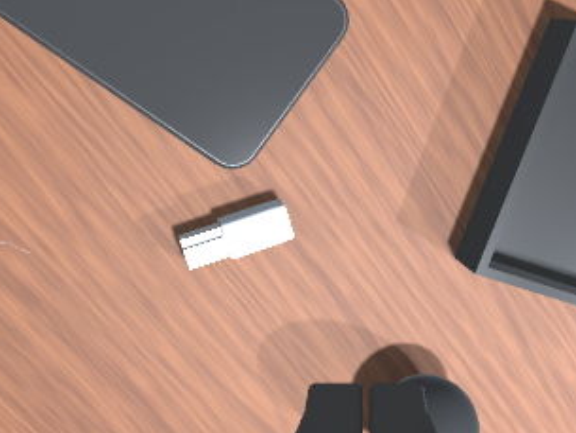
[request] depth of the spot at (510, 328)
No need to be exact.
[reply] 13 inches
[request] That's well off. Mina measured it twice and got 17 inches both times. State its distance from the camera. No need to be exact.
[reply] 17 inches
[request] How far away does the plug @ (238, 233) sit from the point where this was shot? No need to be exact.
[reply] 15 inches
